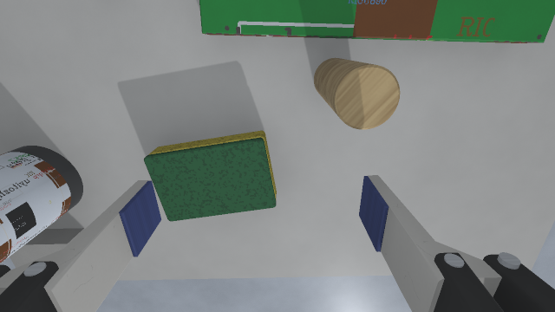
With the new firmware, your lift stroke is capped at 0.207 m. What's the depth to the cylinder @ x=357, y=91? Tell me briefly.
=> Around 0.115 m.
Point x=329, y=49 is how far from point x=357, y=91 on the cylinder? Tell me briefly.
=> About 0.084 m, straight-line.
